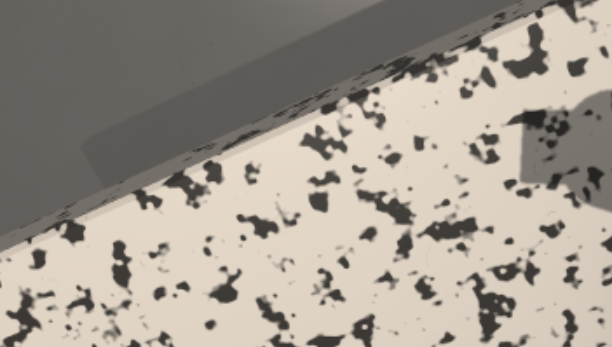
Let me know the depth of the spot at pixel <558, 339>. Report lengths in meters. 0.311
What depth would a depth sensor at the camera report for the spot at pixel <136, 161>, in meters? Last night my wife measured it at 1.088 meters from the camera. 1.088
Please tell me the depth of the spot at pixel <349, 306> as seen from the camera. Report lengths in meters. 0.318
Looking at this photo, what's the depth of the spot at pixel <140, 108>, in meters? 1.065
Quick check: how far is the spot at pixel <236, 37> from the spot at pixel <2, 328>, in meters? 0.71
